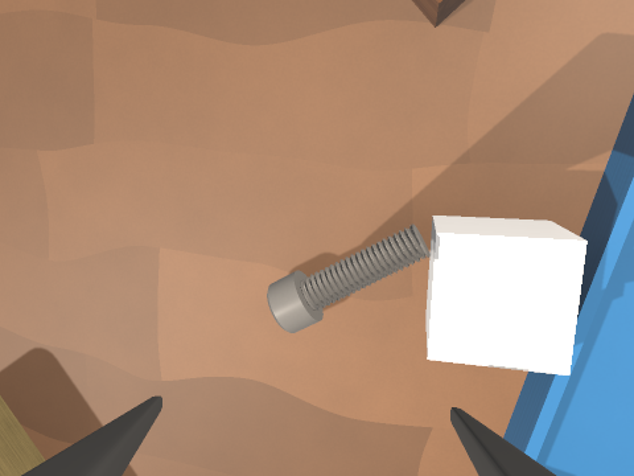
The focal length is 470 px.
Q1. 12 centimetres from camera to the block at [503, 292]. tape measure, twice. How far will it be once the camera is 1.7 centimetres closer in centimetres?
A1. 10.3

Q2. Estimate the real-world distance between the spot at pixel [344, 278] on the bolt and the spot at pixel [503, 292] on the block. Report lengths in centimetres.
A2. 4.9

